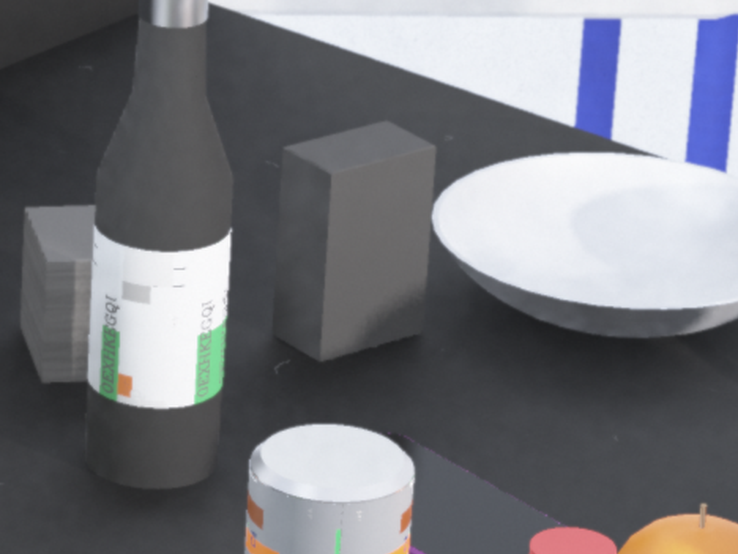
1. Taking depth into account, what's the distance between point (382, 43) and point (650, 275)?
Around 195 centimeters
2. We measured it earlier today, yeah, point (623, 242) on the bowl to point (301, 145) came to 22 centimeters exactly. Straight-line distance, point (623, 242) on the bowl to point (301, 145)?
22 centimeters
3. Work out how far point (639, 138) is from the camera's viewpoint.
Around 448 centimeters
